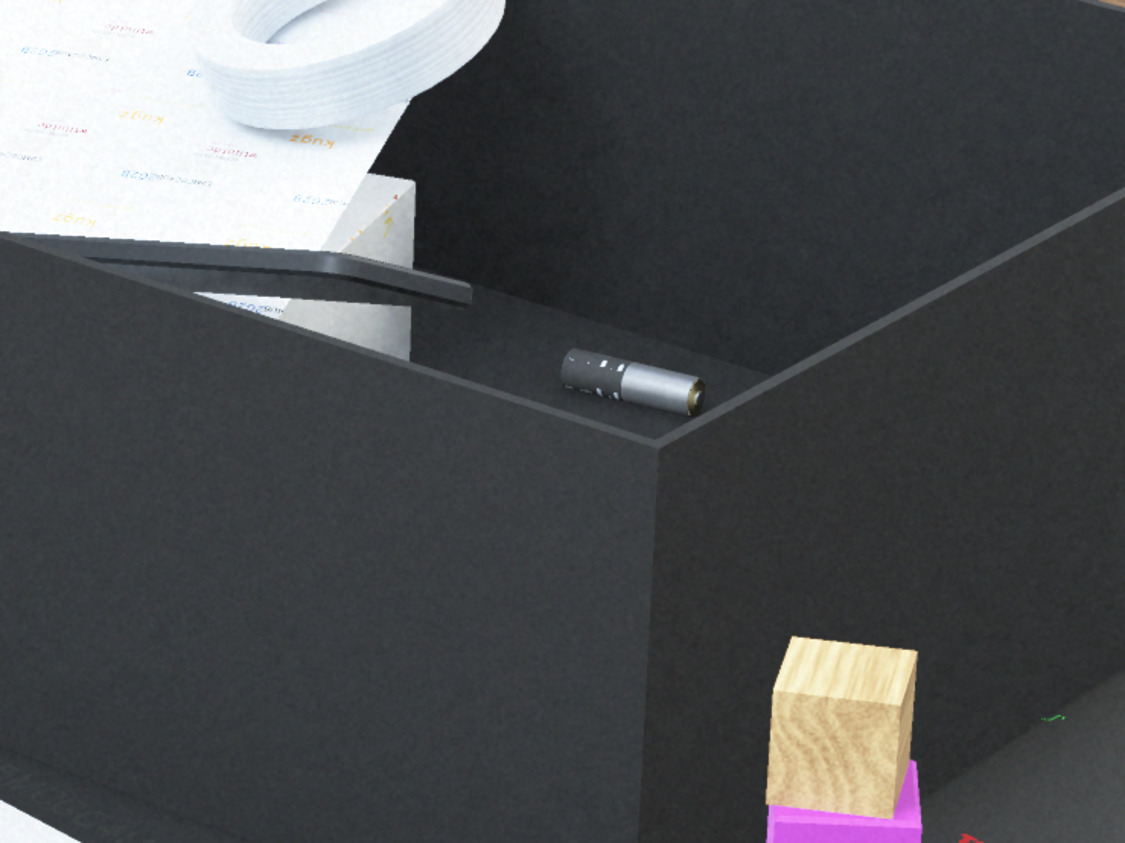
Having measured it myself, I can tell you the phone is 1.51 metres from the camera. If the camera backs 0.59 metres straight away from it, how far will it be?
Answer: 2.1 metres
